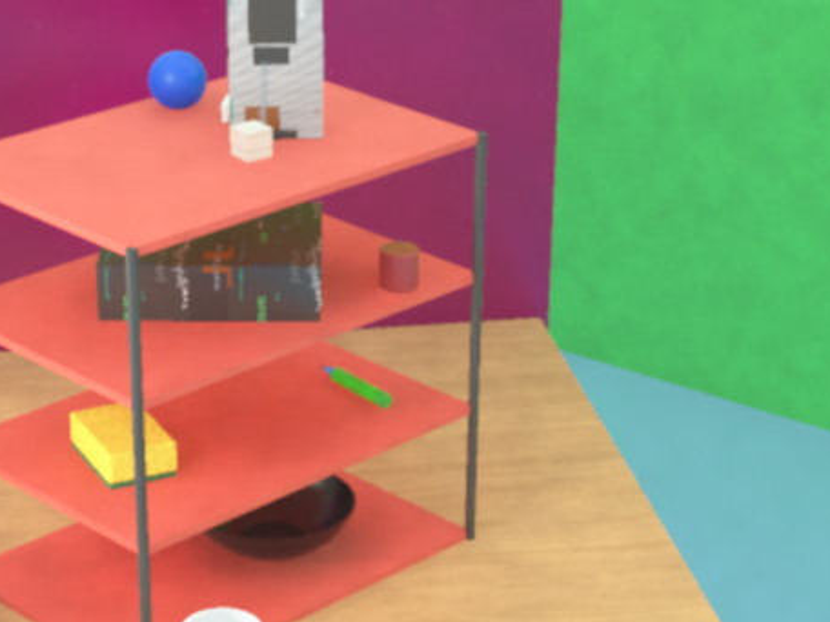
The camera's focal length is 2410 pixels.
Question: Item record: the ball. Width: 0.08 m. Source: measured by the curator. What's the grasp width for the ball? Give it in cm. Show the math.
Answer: Actual span ≈ 8.0 cm (your figure)
So the width is 8.0 cm.
